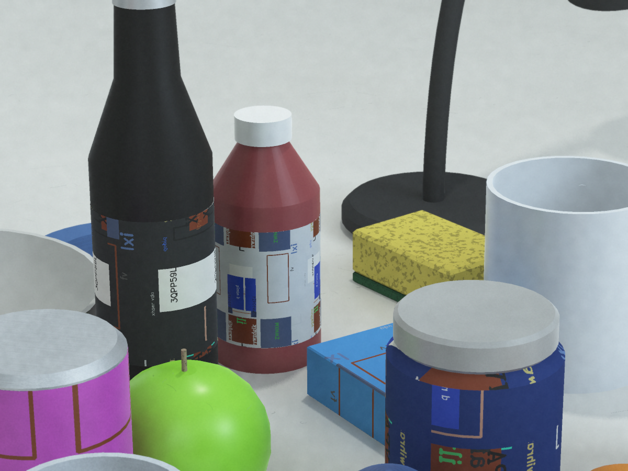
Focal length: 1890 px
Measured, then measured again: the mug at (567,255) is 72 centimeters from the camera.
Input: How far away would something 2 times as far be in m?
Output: Going by the figure you gave, it's 1.44 meters.
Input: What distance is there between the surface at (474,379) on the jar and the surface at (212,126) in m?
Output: 0.479 meters
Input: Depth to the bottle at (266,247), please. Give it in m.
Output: It's 0.74 meters away.
